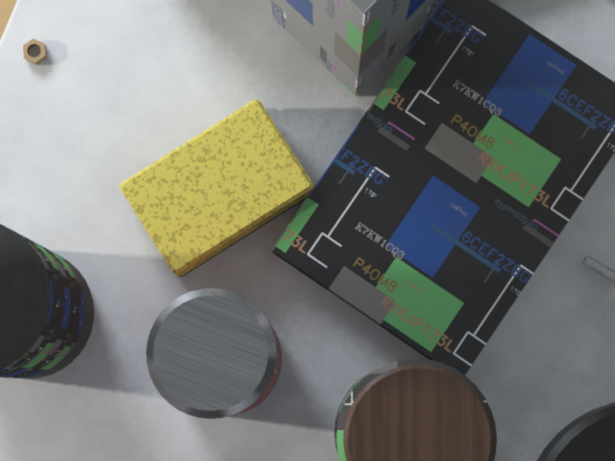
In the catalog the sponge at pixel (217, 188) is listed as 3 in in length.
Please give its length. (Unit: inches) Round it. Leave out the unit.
3

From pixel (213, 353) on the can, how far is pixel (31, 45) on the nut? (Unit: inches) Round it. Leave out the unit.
8

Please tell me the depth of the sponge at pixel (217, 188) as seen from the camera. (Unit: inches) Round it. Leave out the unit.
29

